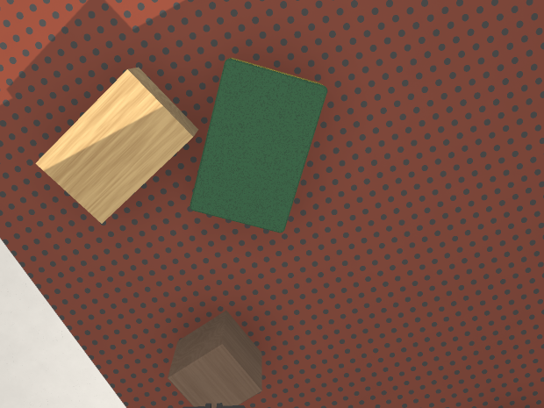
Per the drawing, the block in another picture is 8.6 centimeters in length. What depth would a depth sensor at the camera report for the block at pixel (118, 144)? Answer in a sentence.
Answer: The block at pixel (118, 144) sits 31.8 centimeters from the camera.
